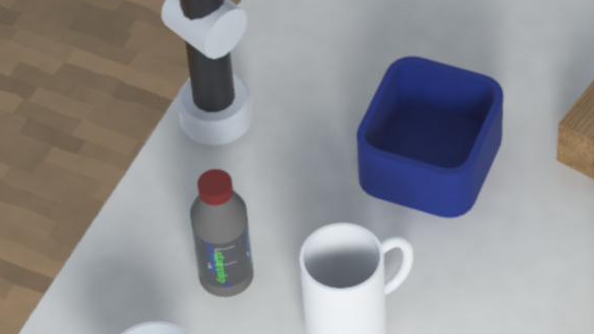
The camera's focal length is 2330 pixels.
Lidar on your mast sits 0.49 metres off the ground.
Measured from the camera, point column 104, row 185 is 3.05 metres away.
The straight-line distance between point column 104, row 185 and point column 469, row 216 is 1 metre.
